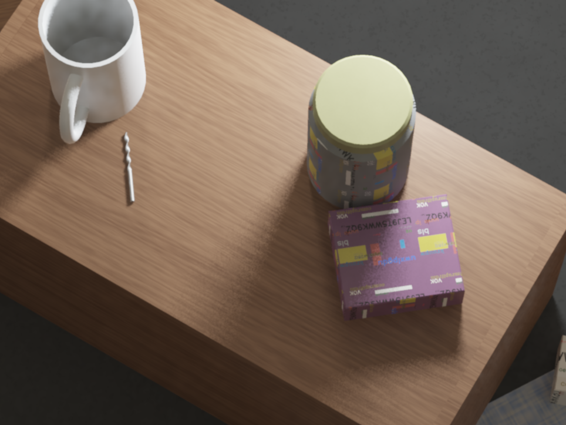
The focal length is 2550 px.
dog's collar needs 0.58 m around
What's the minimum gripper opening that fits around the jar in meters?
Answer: Approx. 0.07 m.
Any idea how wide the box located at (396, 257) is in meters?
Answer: Approx. 0.09 m.
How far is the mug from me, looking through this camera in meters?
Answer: Approx. 1.89 m.
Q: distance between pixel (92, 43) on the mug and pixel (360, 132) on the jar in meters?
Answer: Approx. 0.26 m.
